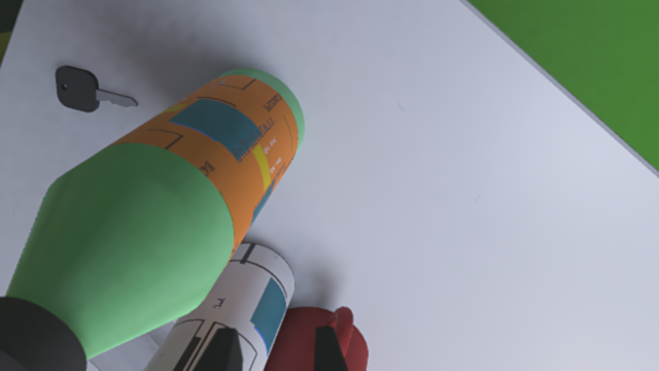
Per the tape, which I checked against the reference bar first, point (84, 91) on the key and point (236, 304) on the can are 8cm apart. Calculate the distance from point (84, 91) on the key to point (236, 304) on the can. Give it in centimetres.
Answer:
8 cm
